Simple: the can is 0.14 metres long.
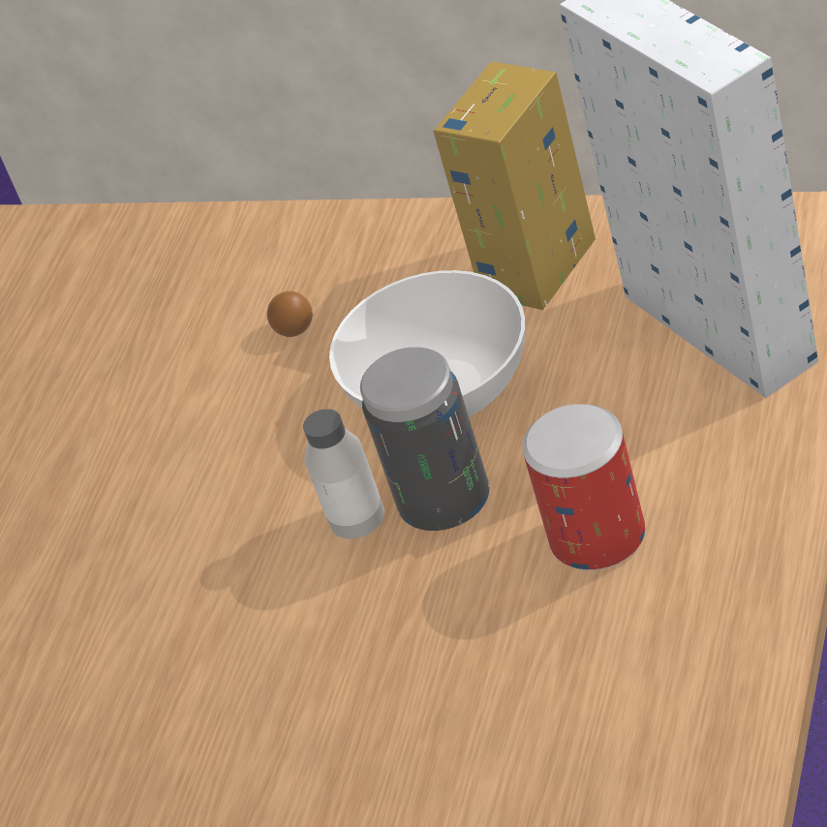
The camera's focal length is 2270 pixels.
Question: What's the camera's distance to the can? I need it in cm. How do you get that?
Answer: Real span = 14.0 cm (from the question)
Edge pixels: (563, 406), (604, 567)
Span in pixels = √((604 − 563)² + (567 − 406)²) = 166 px
Depth = focal length × real span ÷ span in pixels = 2270 × 14.0 ÷ 166 = 191.4 cm
